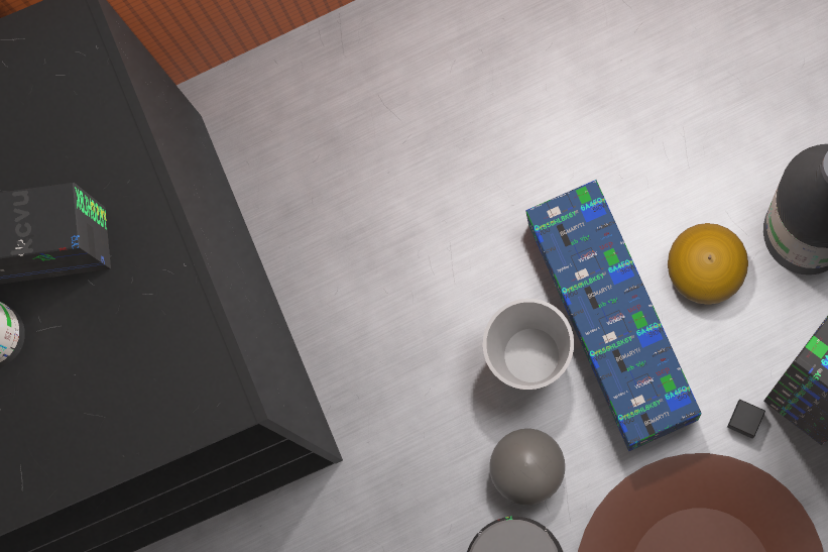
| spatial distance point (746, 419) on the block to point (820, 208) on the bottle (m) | 0.25 |
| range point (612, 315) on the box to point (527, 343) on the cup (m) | 0.1 |
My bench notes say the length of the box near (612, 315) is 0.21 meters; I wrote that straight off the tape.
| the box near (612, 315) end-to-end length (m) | 0.21 |
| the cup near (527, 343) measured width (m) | 0.07 |
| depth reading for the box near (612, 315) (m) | 1.84 |
